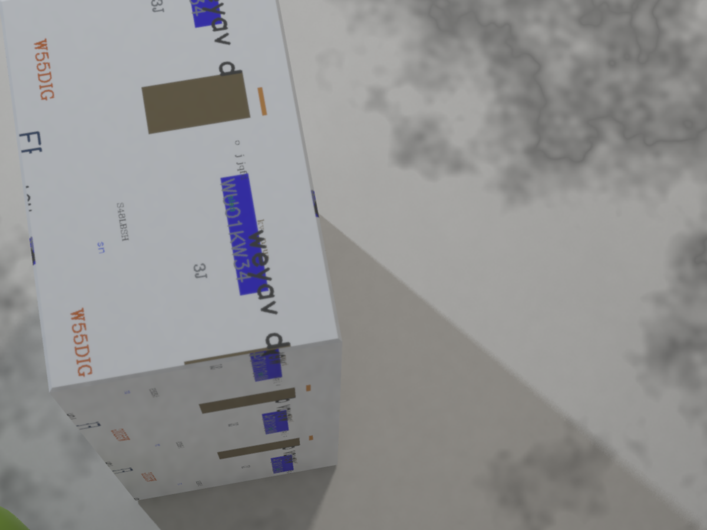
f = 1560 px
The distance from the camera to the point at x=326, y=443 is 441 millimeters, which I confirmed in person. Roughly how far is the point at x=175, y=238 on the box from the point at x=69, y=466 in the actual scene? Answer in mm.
164
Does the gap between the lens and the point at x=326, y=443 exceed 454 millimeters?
nope
